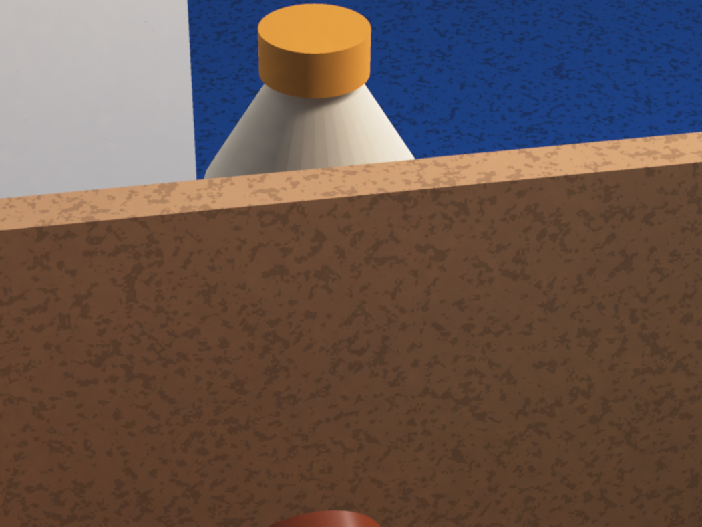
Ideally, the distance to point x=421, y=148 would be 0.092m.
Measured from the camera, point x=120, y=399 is 0.322m away.
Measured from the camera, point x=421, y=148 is 2.153m away.
